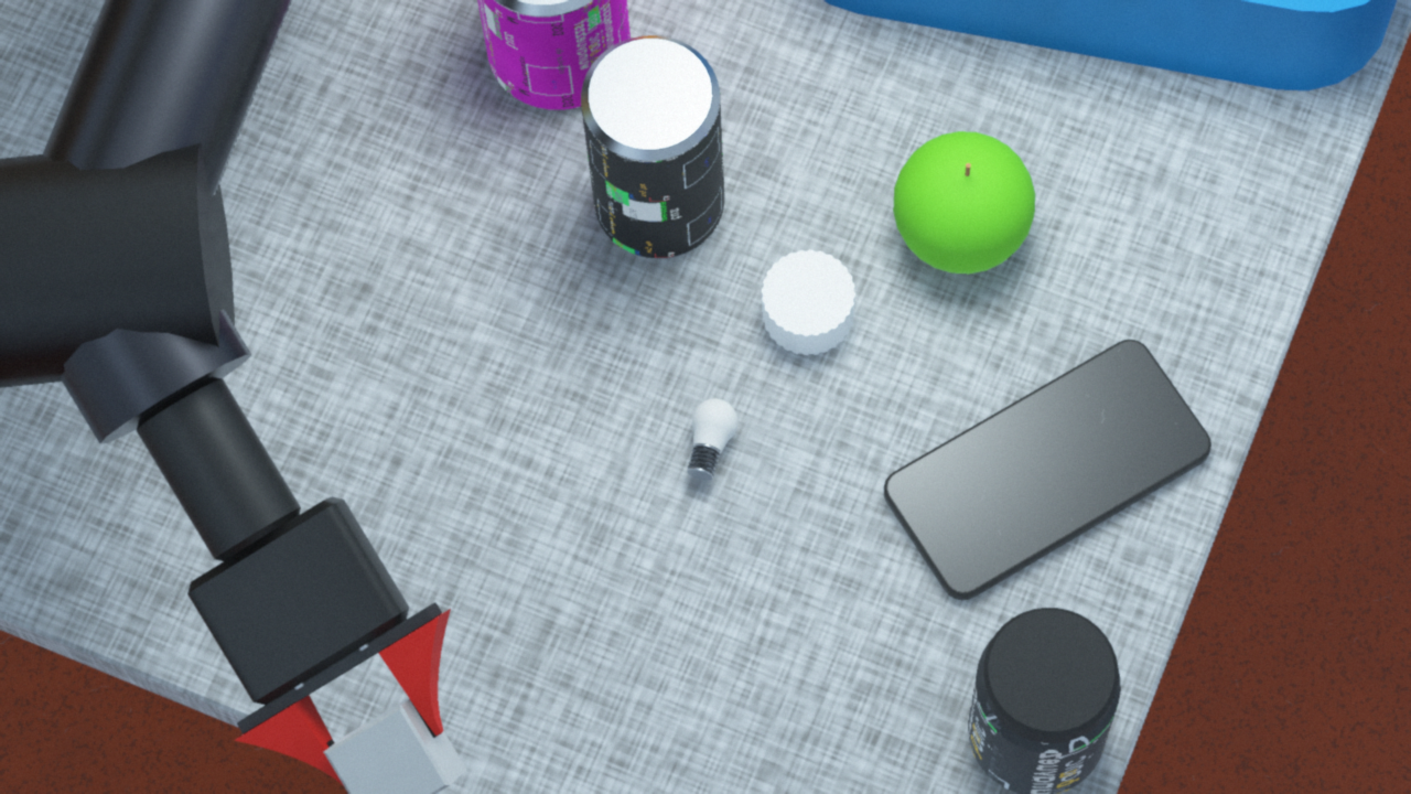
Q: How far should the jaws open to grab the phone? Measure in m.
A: 0.07
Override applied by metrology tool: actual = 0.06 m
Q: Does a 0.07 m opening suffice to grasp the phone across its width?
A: yes
